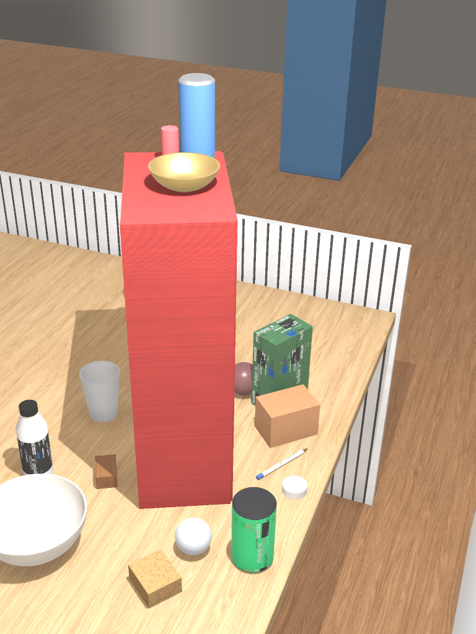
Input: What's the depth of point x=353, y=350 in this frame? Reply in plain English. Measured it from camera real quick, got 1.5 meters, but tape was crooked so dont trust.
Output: Point x=353, y=350 sits 1.736 meters from the camera.
